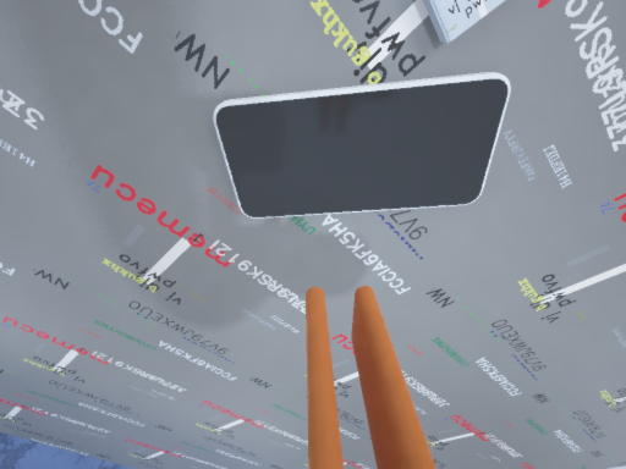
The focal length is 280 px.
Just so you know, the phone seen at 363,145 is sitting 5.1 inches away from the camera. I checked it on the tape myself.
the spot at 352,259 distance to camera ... 7.1 inches.
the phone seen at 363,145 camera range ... 5.1 inches.
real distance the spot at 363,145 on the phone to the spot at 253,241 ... 3.4 inches.
